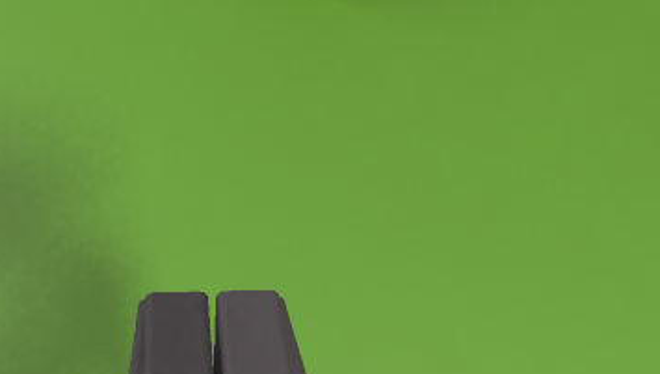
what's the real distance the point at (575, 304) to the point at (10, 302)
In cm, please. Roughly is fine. 16
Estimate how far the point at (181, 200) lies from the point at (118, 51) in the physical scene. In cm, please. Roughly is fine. 7
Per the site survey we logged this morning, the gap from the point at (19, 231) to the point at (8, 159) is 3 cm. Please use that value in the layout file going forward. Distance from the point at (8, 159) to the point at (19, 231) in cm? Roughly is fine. 3
